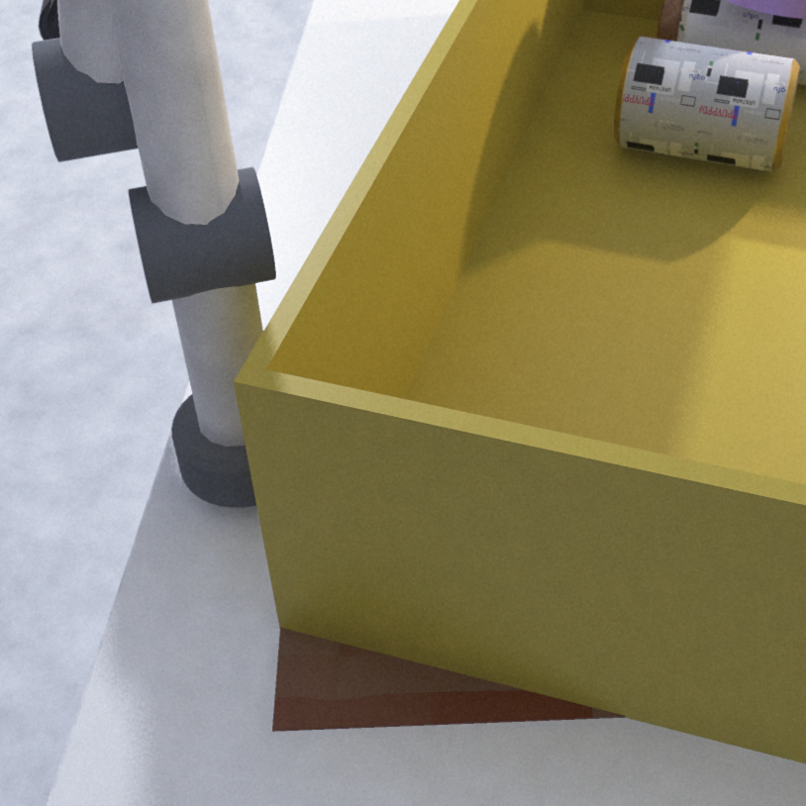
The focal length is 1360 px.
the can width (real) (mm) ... 72
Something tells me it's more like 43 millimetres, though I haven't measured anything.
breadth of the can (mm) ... 72
